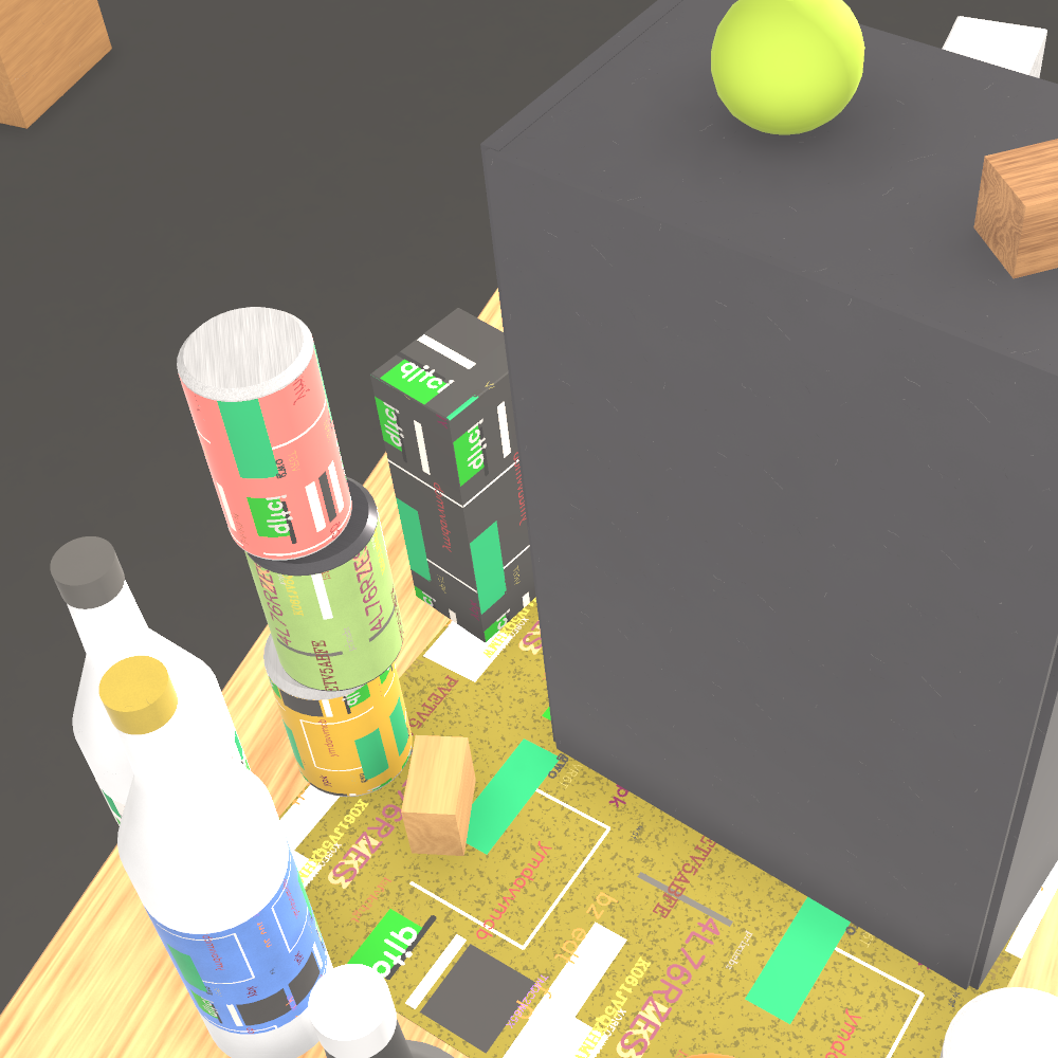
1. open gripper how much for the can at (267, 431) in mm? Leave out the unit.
64
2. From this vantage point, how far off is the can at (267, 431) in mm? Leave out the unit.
774
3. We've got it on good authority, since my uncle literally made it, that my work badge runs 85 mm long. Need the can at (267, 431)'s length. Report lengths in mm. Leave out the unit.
132
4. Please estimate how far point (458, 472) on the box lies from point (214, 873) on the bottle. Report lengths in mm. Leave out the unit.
300
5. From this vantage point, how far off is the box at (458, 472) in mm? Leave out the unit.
959
